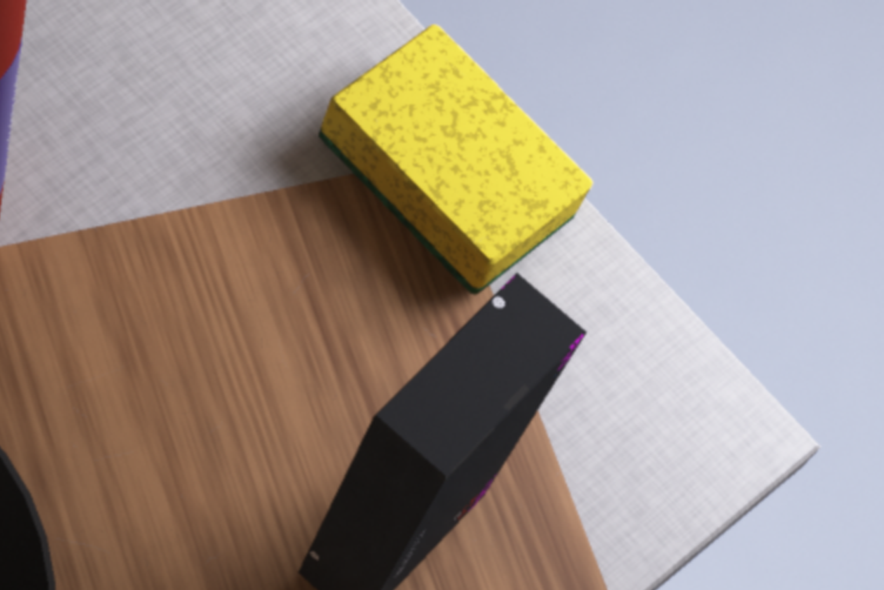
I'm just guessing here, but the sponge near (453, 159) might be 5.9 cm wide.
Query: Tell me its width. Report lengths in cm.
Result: 8
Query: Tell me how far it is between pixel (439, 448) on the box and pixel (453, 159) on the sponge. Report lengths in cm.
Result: 26
